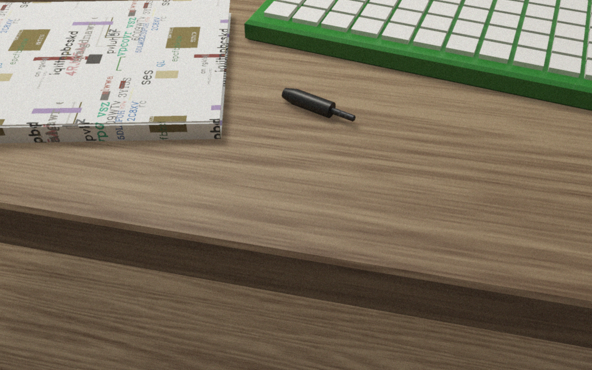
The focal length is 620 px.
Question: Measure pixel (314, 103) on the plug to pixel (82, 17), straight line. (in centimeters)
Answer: Close to 17 cm.

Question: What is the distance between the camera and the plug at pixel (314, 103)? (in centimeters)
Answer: It's about 33 cm away.

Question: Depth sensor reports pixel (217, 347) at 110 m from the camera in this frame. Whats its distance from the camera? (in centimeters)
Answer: About 110 cm, going by the photo. Is 110 m a typo?

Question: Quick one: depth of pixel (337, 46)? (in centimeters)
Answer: It's roughly 37 cm from the lens.

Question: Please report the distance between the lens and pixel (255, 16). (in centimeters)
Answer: 39 cm or so.

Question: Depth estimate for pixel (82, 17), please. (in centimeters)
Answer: That's 39 cm.

